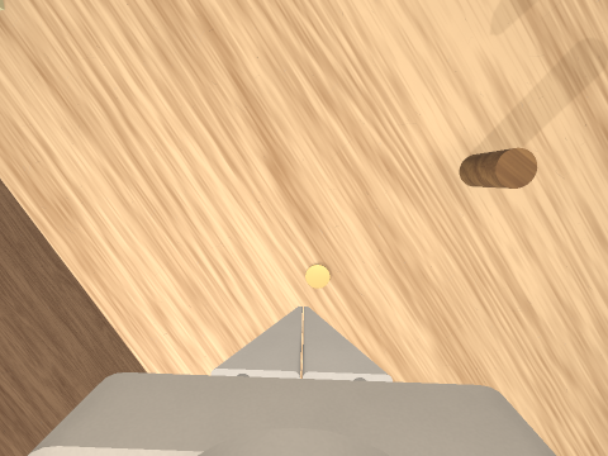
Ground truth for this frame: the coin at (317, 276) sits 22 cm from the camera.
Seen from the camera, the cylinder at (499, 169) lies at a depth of 16.5 cm.
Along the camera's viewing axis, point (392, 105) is 20.3 cm out.
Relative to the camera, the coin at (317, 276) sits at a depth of 22 cm.
